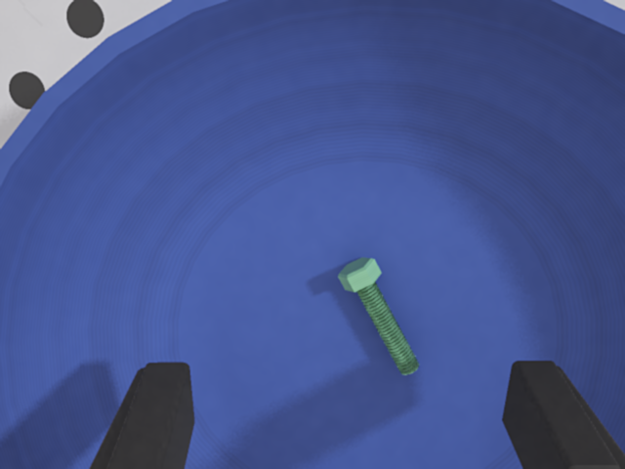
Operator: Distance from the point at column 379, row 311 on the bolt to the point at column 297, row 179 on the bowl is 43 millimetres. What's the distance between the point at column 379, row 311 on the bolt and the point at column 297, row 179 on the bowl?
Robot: Using the given value, 43 millimetres.
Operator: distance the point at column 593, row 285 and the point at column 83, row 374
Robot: I get 143 millimetres.
